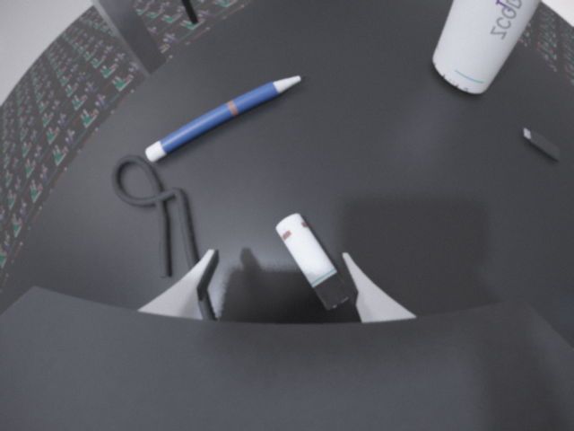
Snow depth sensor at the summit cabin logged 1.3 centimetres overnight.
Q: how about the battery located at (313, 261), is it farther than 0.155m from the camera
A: nope
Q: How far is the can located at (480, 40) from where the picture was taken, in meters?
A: roughly 0.11m
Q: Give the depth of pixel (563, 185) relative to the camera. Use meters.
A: roughly 0.128m
